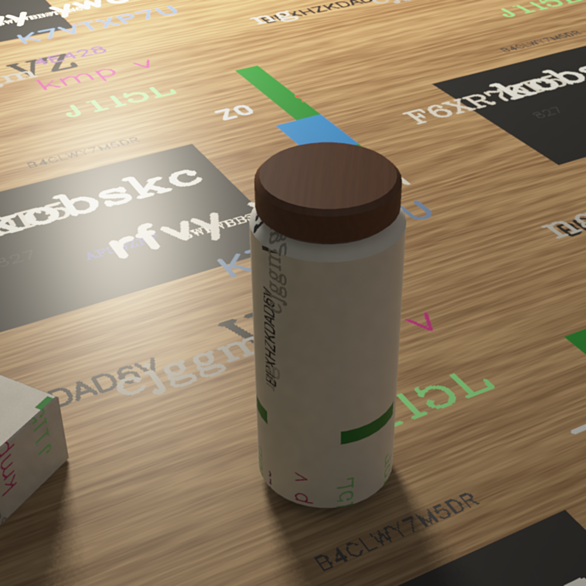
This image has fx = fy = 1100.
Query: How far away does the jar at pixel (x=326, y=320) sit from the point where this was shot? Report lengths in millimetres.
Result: 418 mm
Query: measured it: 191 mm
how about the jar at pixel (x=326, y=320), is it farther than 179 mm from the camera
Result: Yes
